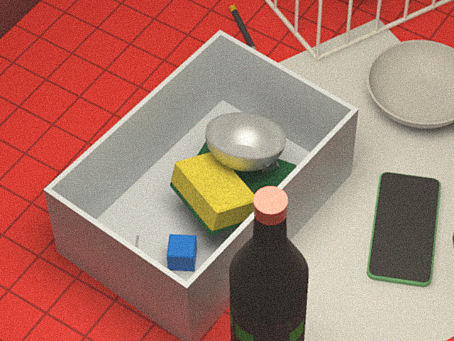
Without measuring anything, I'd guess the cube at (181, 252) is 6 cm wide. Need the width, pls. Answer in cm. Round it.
3
